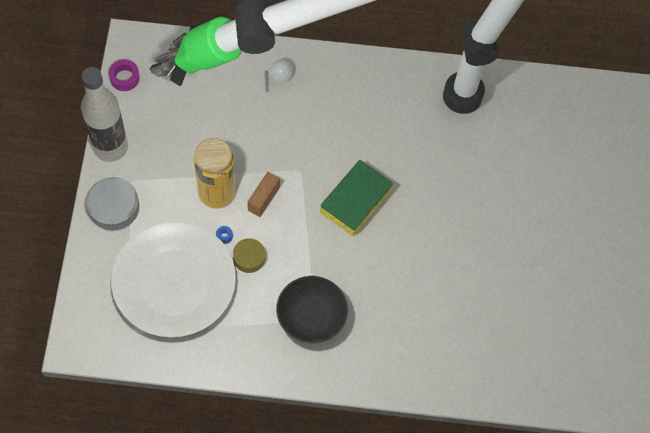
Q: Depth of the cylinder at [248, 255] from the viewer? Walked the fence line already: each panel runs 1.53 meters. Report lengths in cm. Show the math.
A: Actual span ≈ 5.1 cm
Opposite edges: (233, 255), (264, 255)
Span in pixels = 264 − 233 = 31 px
Focal length ≈ 1170 px
Distance = focal length × actual span / span in pixels = 1170 × 5.1 / 31 = 192.5 cm
